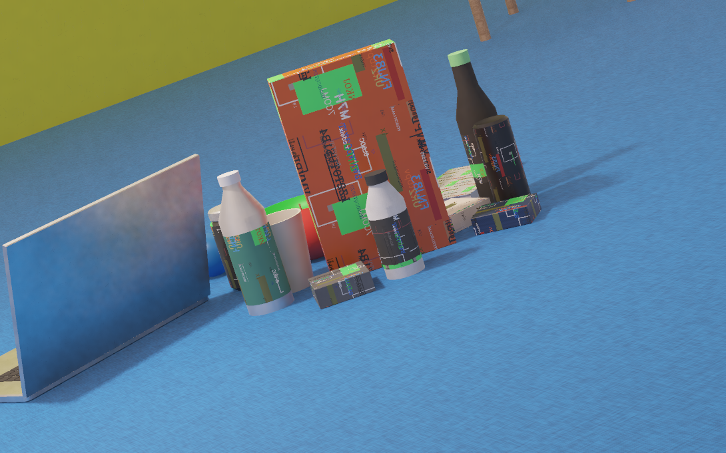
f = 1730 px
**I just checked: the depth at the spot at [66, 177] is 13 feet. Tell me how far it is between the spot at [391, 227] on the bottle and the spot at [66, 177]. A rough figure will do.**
6 feet

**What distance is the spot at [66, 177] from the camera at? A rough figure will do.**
13 feet

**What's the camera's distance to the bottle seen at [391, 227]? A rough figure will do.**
7 feet

